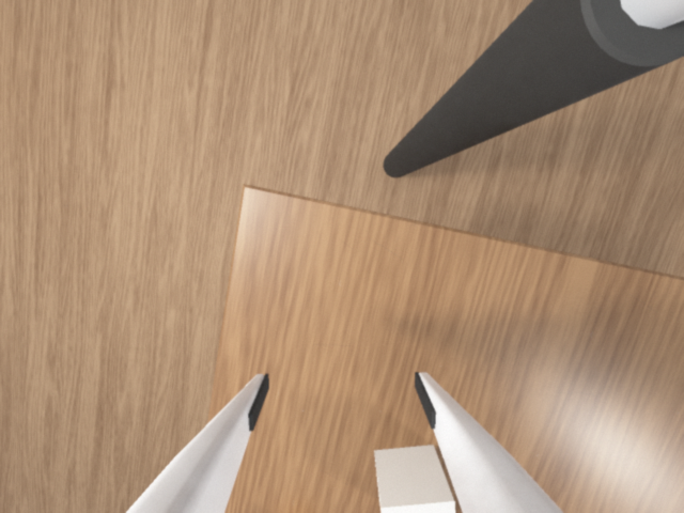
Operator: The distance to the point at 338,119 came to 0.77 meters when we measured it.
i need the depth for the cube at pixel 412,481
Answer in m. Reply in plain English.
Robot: It's 0.165 meters away.
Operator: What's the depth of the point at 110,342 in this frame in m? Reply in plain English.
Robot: Depth: 0.875 meters.
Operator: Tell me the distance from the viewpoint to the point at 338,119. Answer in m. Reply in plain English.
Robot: You said it's 0.77 meters.
